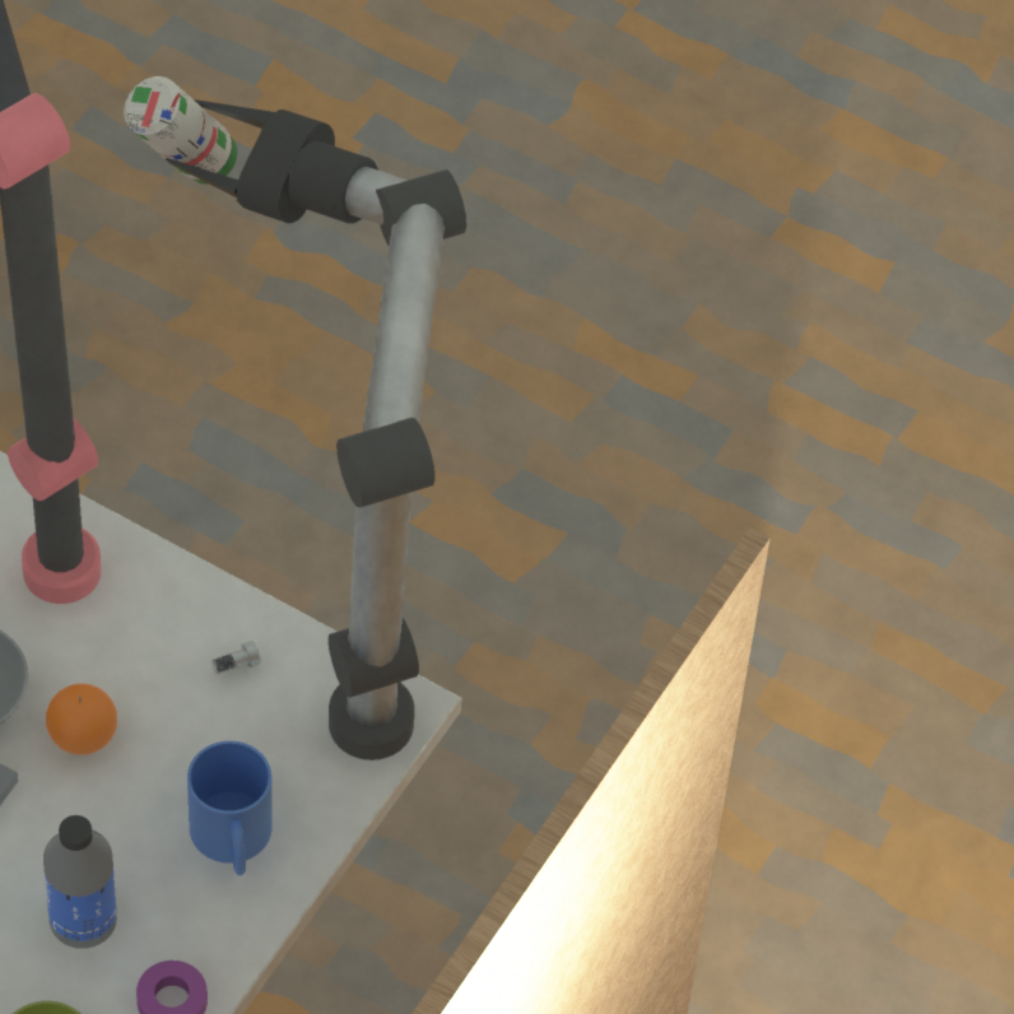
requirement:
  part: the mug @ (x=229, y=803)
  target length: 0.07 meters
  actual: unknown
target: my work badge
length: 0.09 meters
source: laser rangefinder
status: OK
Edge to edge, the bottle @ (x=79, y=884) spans 0.06 meters.
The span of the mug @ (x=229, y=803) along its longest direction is 0.12 meters.
